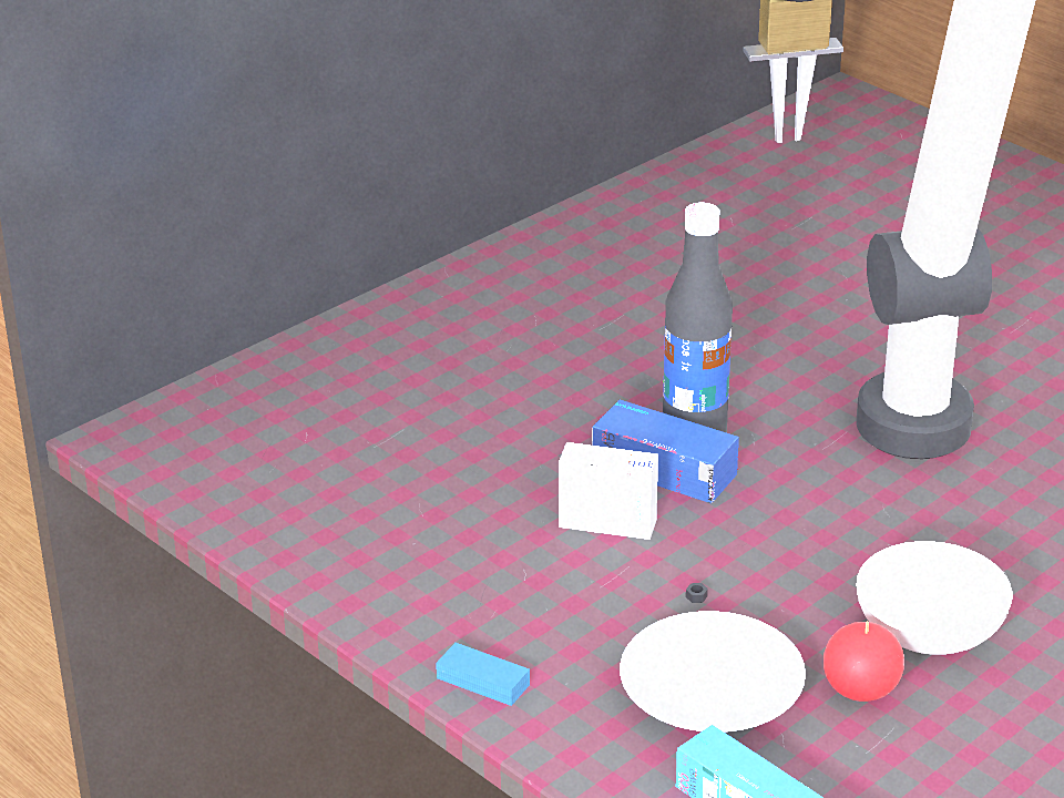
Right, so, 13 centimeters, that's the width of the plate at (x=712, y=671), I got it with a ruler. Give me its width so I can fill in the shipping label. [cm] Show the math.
Real span ~ 13.0 cm (given)
Answer: 13.0 cm
